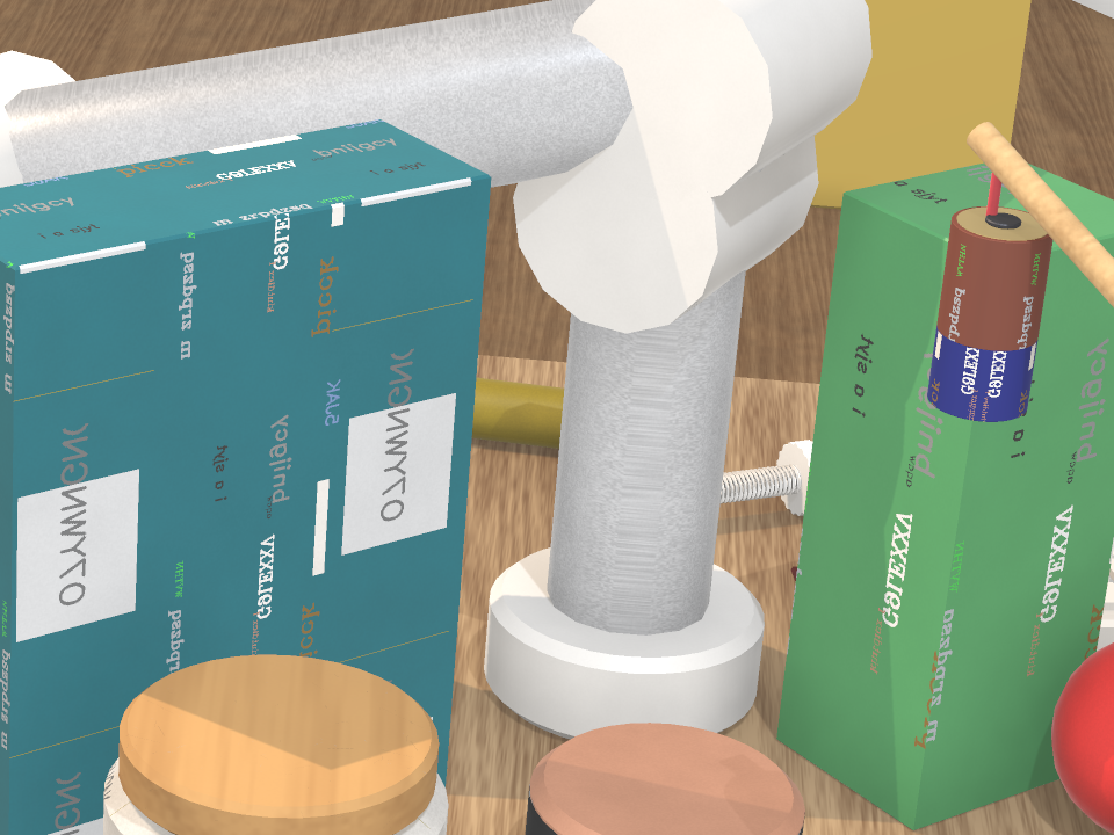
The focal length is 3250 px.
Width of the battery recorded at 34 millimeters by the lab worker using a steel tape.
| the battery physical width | 34 millimeters |
